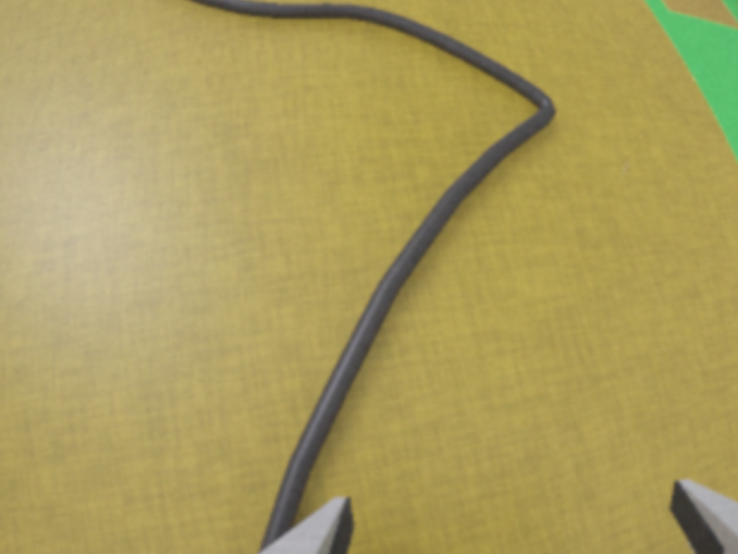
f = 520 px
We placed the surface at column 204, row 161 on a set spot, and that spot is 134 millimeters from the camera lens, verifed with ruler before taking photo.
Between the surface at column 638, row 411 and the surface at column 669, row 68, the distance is 146 millimeters.
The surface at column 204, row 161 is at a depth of 134 millimeters.
